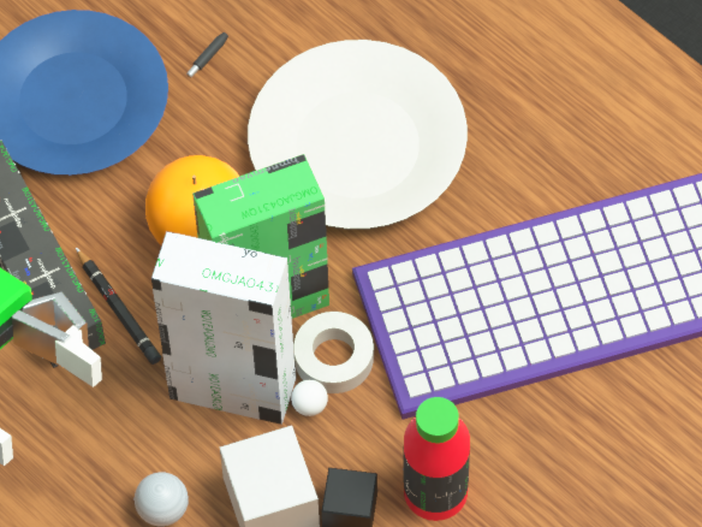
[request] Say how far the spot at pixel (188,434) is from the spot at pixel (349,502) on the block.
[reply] Somewhere around 0.5 feet.
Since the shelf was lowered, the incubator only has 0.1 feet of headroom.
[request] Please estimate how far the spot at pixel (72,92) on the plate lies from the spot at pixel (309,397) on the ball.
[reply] About 1.1 feet.
